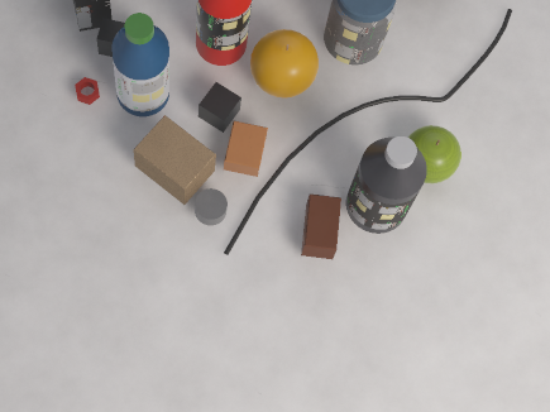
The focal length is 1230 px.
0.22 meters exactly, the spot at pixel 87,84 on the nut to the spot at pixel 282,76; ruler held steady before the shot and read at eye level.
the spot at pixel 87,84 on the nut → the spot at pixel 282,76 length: 0.22 meters
